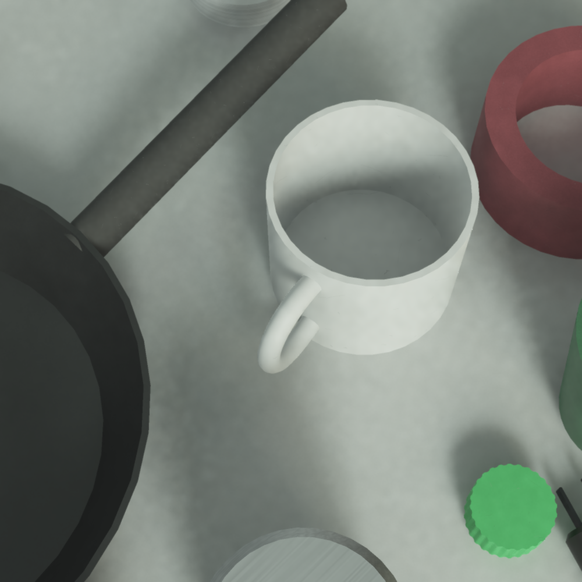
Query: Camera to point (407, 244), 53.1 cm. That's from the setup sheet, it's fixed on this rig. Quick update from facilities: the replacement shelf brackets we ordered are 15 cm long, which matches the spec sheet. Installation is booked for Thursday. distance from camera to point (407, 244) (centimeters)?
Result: From what you told me, 53.1 centimeters.
